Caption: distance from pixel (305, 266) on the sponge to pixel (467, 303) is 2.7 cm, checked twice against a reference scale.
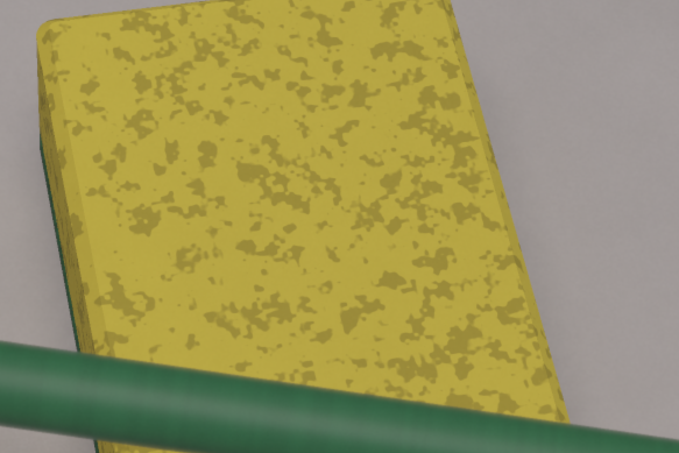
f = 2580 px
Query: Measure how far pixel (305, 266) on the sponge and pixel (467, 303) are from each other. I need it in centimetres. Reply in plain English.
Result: It comes to 2.7 cm.
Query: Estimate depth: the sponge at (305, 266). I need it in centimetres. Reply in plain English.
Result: It's 42 cm away.
